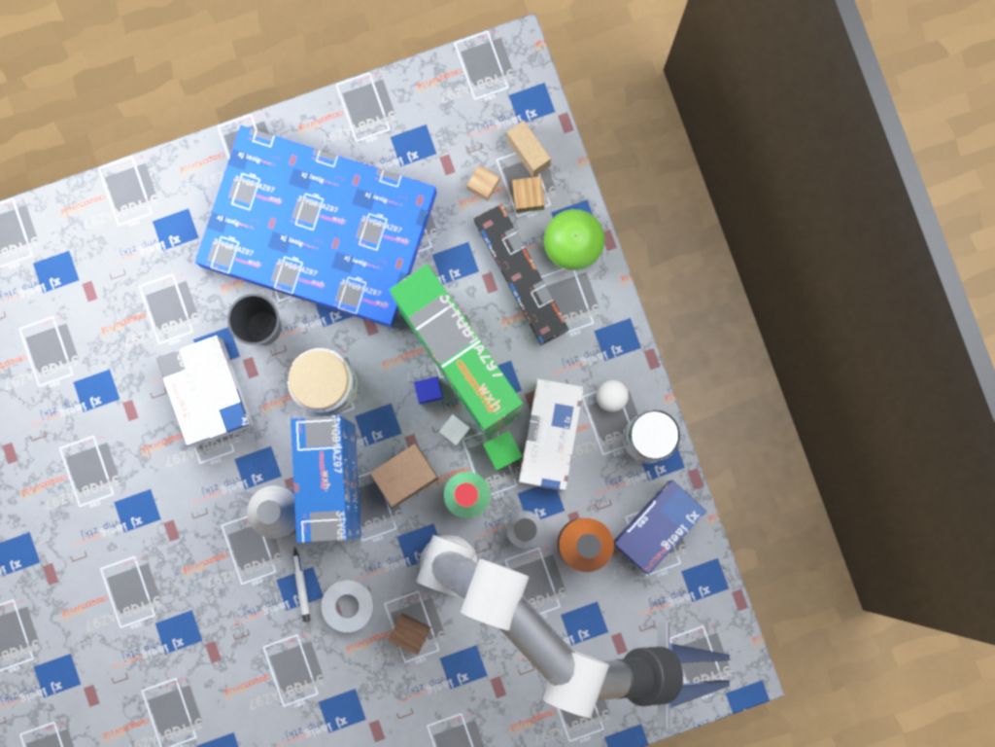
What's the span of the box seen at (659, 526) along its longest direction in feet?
0.4 feet
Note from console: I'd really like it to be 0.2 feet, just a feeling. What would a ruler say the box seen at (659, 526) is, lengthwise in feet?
0.4 feet
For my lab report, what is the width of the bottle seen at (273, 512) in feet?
0.2 feet
